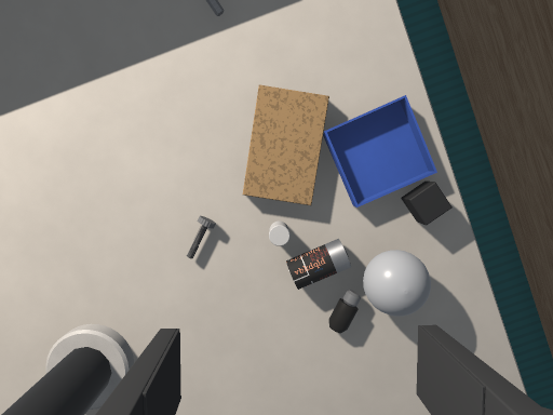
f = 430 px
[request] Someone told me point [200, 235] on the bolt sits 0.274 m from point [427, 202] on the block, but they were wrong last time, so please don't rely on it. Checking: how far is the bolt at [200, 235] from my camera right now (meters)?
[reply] 0.456
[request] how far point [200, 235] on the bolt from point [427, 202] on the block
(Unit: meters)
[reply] 0.237
